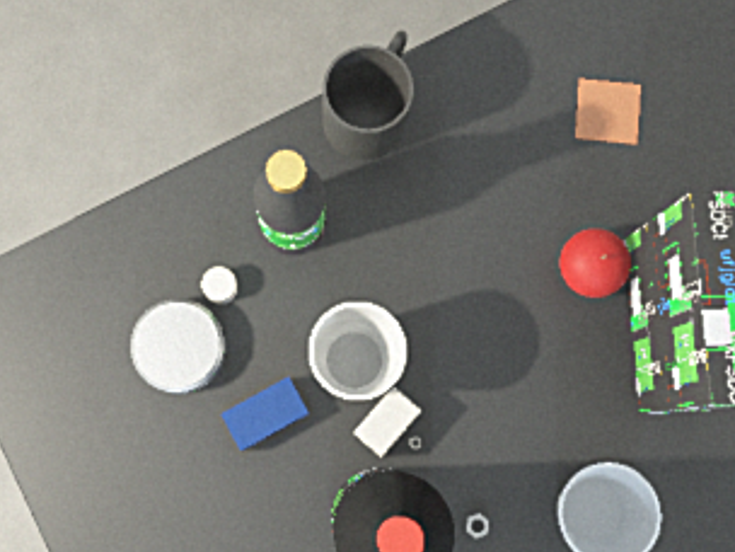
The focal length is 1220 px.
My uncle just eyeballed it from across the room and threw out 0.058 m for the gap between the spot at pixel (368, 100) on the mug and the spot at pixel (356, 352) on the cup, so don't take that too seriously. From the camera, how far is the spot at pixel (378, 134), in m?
1.082
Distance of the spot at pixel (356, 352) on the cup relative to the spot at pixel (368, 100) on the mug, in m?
0.243
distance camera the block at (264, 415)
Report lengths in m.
1.105
